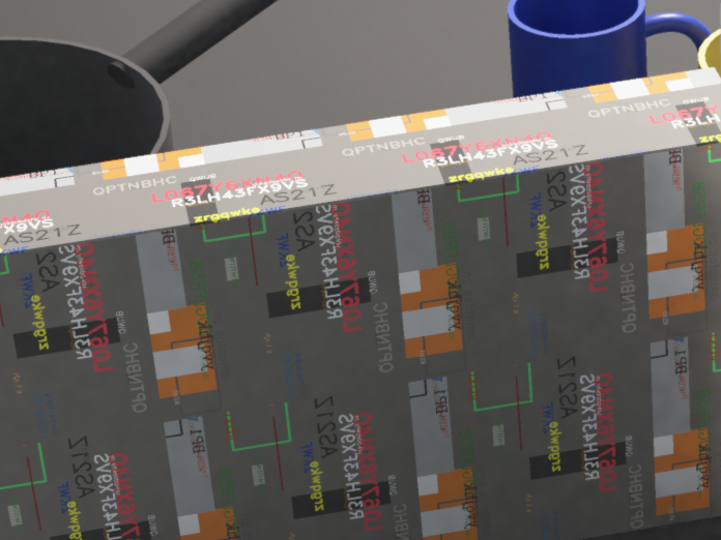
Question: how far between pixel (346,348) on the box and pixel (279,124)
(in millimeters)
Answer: 414

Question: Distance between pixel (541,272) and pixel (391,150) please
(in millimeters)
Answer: 77

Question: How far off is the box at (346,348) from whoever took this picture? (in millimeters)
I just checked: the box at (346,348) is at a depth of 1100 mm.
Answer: 1100

